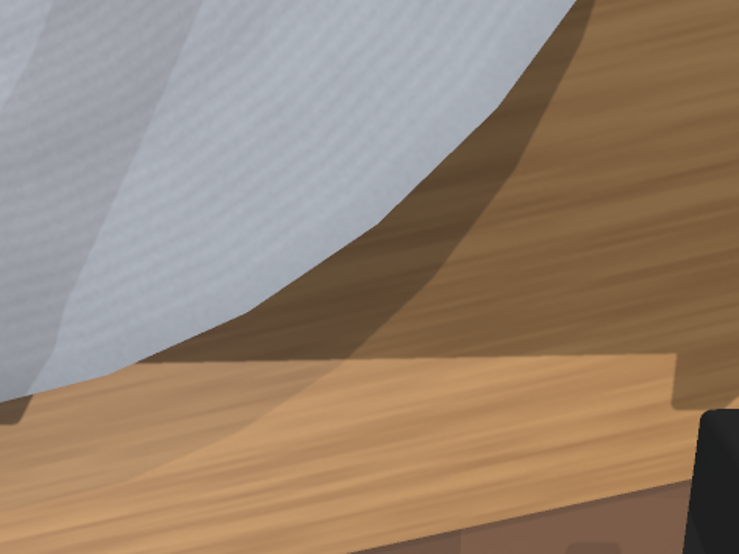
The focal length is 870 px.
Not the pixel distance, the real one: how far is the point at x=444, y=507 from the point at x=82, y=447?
5 centimeters
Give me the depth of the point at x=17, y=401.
11.5 centimeters
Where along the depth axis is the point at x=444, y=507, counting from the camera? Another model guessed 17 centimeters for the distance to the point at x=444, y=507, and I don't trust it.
12 centimeters
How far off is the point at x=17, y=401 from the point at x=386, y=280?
5.1 centimeters
